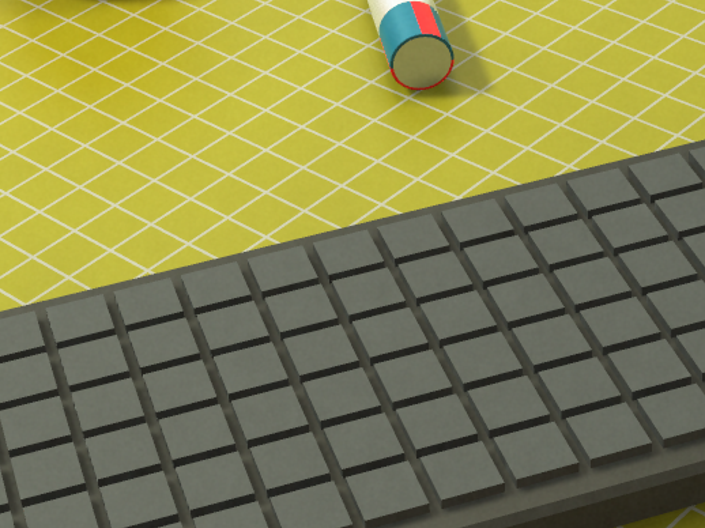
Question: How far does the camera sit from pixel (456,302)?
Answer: It's about 0.539 m away.

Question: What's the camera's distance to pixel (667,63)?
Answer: Somewhere near 0.658 m.

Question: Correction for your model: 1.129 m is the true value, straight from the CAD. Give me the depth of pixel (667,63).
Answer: 1.129 m.

